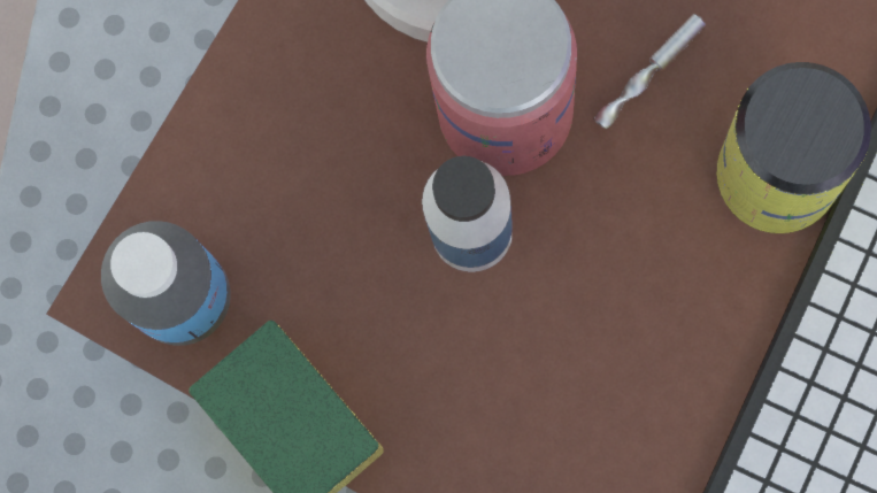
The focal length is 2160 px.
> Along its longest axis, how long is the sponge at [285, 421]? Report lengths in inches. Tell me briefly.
Around 3.5 inches, longest side.
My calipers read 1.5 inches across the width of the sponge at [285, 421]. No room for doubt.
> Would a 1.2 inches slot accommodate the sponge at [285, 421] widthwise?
no
